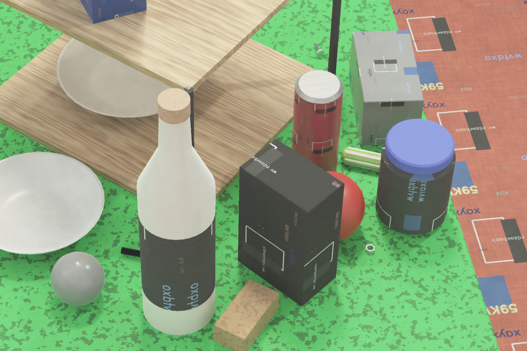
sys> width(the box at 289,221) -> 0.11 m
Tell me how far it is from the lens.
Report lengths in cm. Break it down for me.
Real span ≈ 11.0 cm (from the question)
Endpoints: (238, 218), (340, 227)
Span in pixels = √((340 - 238)² + (227 - 218)²) = 102 px
Focal length ≈ 1530 px
Distance from the camera = focal length · real span / span in pixels = 1530 · 11.0 / 102 = 165.0 cm
